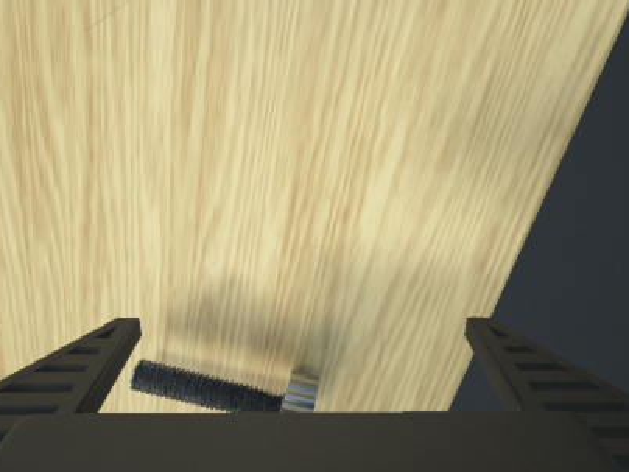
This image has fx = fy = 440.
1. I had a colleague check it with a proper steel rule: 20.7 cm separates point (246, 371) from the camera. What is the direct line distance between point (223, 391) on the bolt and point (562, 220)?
Straight line: 112.1 cm.
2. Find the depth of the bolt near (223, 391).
18.7 cm.
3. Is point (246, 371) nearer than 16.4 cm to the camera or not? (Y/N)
N.
